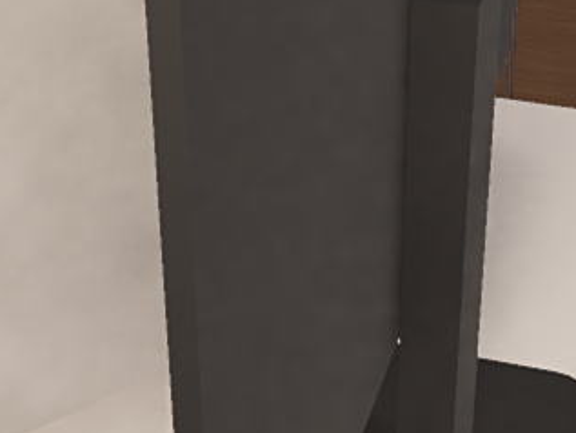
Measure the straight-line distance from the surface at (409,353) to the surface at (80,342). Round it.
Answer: 20 cm.
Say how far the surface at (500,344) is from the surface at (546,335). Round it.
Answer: 3 cm.
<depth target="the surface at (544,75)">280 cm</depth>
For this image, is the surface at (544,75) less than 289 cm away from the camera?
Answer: Yes.
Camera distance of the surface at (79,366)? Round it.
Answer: 74 cm.
